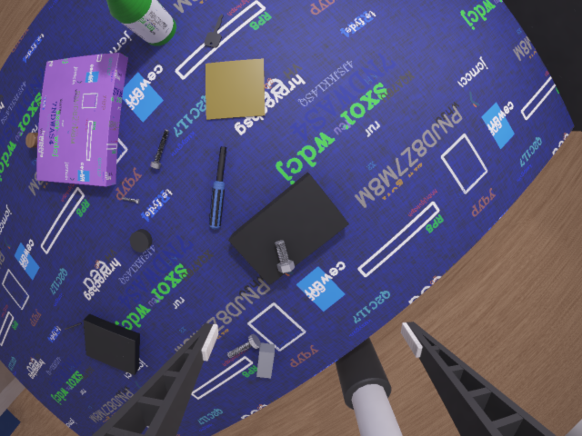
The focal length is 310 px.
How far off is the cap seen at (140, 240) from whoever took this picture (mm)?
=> The distance between the lens and the cap seen at (140, 240) is 411 millimeters.
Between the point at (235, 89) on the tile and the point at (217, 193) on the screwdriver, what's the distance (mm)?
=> The direct distance between the point at (235, 89) on the tile and the point at (217, 193) on the screwdriver works out to 141 millimeters.
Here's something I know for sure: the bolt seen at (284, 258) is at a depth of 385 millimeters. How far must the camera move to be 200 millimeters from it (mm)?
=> That would be 185 millimeters.
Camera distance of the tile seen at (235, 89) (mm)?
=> The range from the camera to the tile seen at (235, 89) is 381 millimeters.
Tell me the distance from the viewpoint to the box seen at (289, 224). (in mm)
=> The distance between the lens and the box seen at (289, 224) is 391 millimeters.
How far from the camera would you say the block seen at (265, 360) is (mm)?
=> The depth of the block seen at (265, 360) is 450 millimeters.
